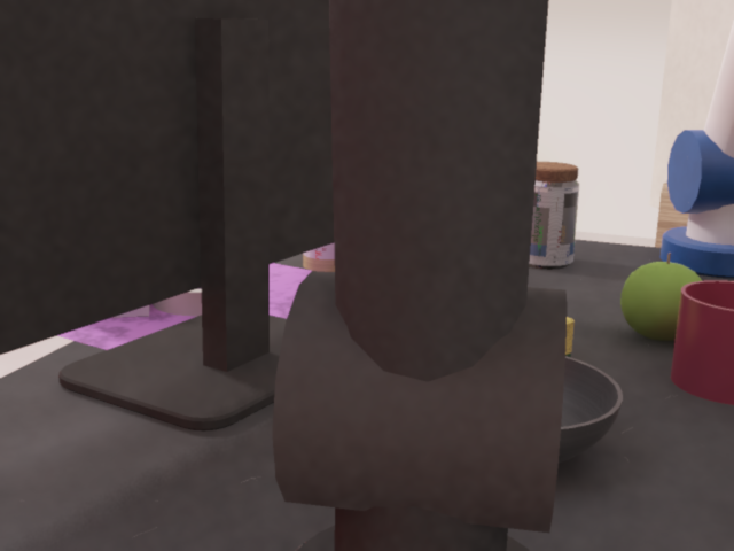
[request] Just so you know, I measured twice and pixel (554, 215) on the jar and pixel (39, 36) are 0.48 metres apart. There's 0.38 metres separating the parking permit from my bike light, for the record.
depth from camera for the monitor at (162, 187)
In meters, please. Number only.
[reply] 0.492
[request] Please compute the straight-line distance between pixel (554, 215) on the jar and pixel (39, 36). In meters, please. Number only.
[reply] 0.48
